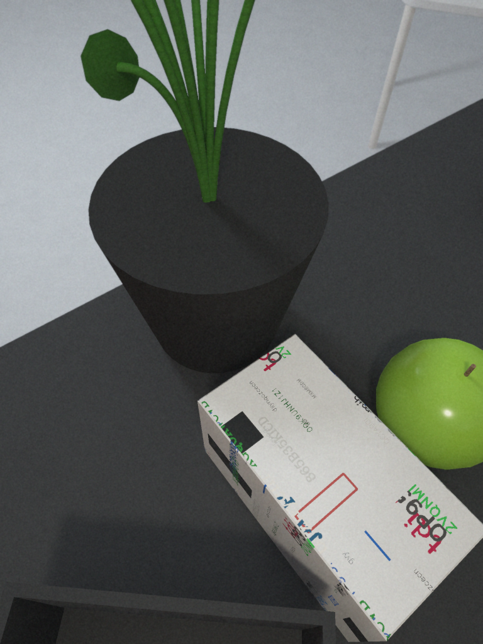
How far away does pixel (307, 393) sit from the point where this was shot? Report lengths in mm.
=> Around 252 mm.
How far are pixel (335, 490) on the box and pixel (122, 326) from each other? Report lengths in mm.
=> Around 211 mm.
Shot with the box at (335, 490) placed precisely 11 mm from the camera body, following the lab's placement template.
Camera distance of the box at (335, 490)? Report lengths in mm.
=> About 225 mm, going by the photo. Is 11 mm a typo?
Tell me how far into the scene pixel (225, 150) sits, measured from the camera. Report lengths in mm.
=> Around 297 mm.
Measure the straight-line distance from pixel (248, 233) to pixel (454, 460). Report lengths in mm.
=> Around 170 mm.
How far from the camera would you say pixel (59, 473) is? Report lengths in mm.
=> Around 306 mm.
